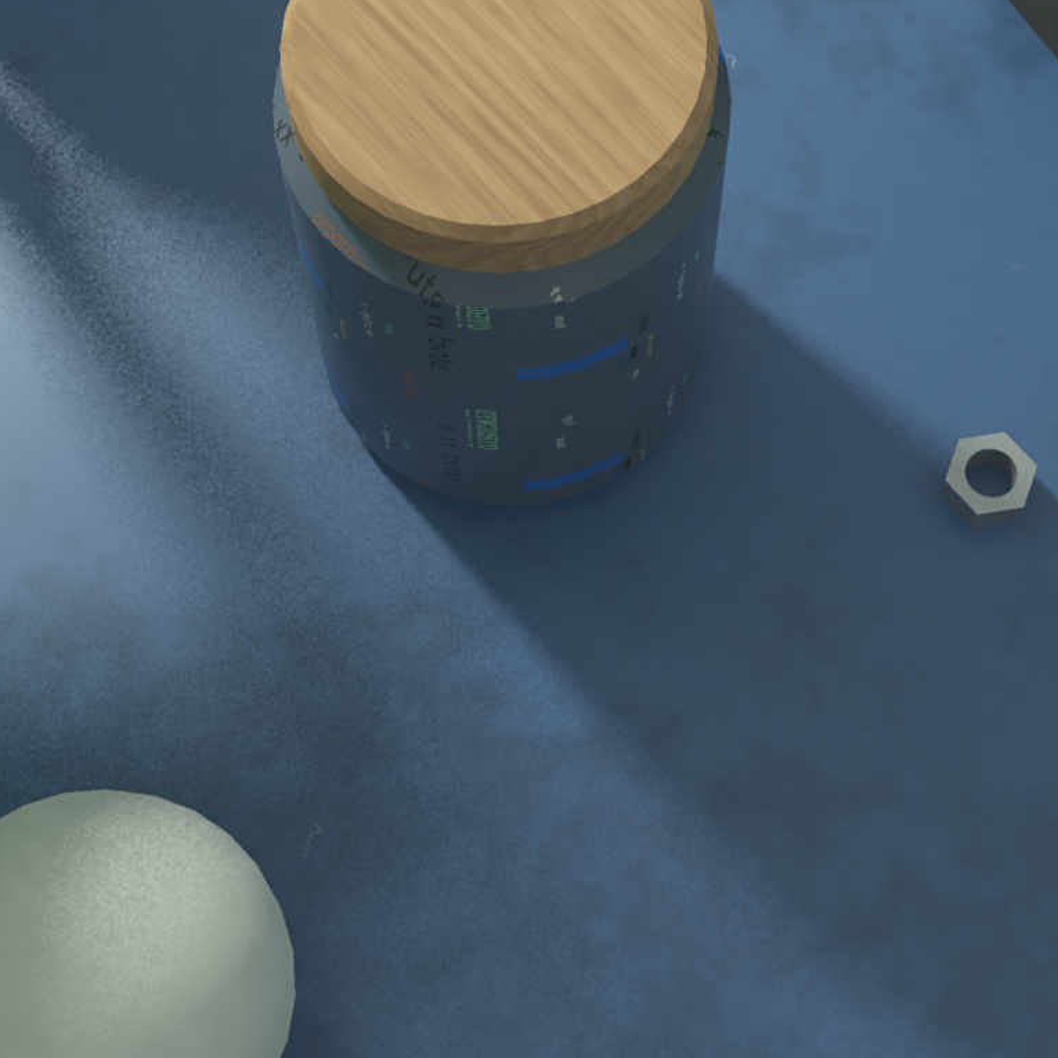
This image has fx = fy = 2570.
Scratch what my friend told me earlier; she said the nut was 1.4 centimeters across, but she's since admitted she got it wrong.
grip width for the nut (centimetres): 1.6
